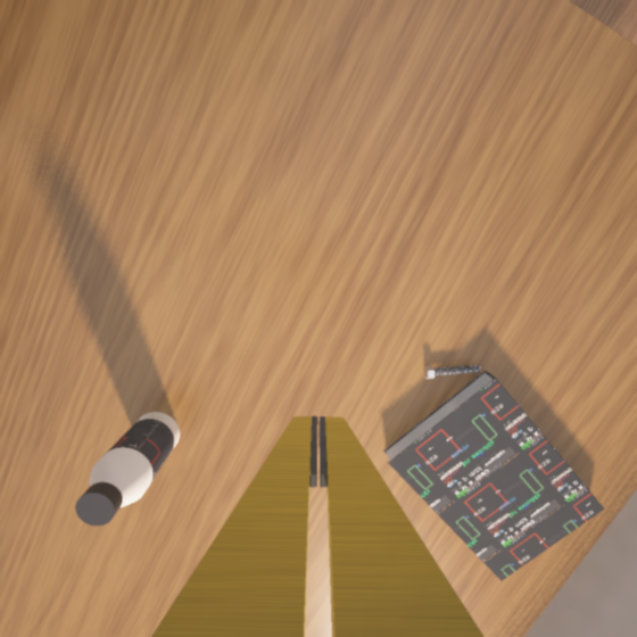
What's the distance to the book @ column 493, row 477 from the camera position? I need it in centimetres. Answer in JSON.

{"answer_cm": 38.9}

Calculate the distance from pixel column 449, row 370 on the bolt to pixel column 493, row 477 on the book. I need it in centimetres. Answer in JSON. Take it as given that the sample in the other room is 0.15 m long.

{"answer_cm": 12.8}

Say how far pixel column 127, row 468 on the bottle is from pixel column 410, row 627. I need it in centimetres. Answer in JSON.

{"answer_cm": 30.9}

